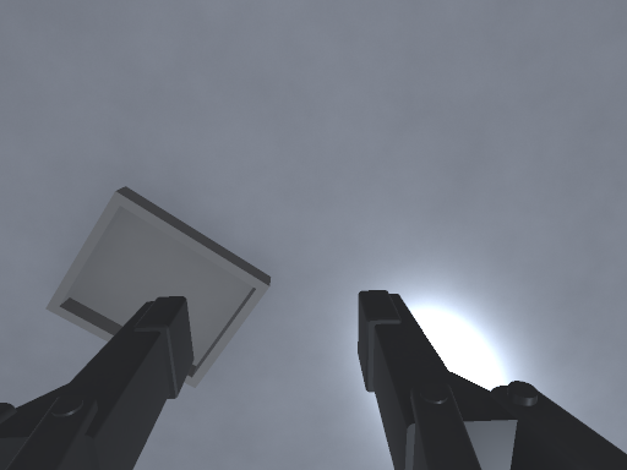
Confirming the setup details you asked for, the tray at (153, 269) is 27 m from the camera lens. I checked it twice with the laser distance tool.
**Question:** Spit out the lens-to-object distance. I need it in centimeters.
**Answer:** About 27 cm, going by the photo. Is 27 m a typo?

